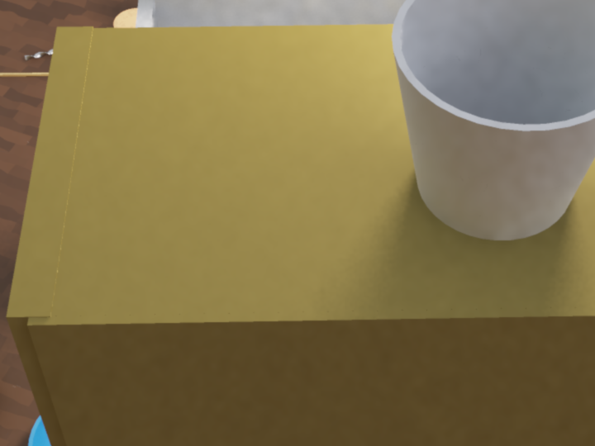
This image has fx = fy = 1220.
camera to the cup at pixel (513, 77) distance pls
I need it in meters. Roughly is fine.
0.5 meters
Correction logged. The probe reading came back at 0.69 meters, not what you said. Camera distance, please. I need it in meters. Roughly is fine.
0.69 meters
